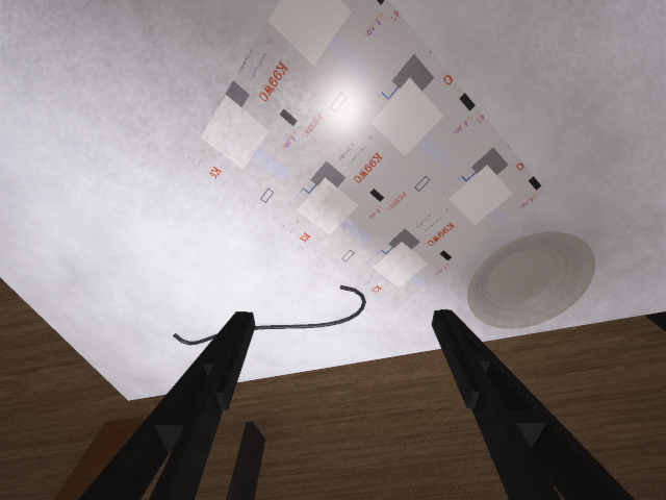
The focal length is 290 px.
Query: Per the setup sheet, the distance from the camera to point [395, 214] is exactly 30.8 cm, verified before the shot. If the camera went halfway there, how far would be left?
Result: 15.4 cm.
